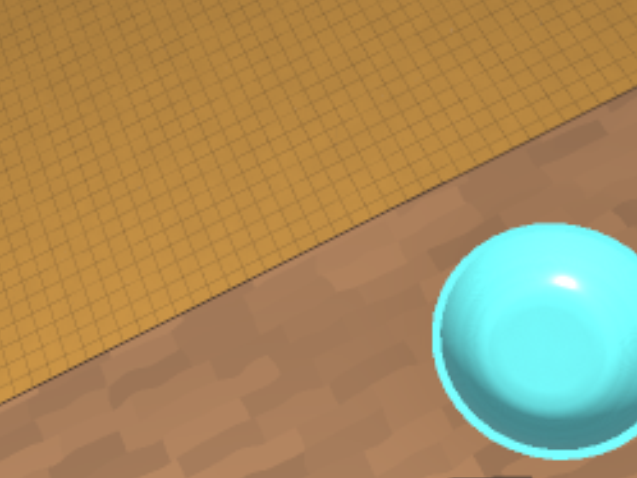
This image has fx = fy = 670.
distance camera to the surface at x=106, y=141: 1.52 meters.
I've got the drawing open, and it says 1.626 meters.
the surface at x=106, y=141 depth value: 1.626 meters.
